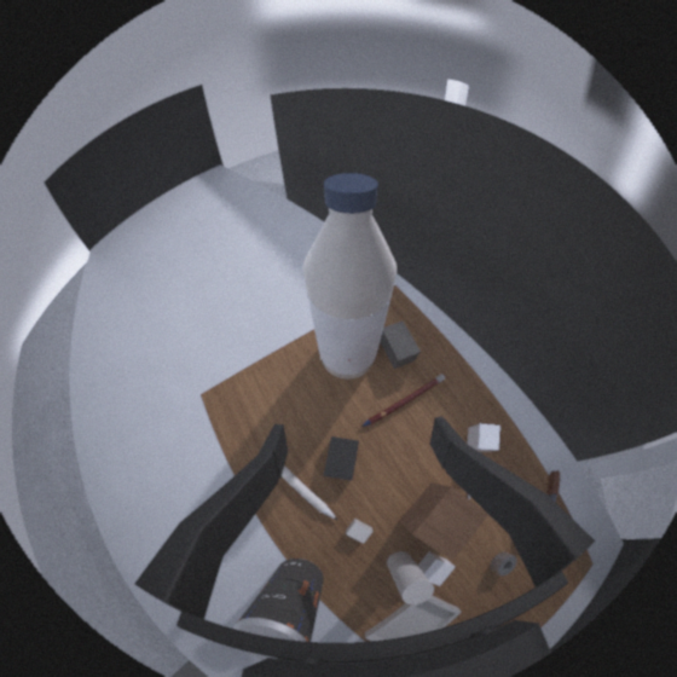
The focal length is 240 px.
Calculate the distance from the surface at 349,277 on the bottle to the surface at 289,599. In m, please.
0.243
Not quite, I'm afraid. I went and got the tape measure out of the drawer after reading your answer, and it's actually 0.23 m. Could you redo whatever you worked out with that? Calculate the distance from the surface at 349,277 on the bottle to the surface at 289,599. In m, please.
0.23
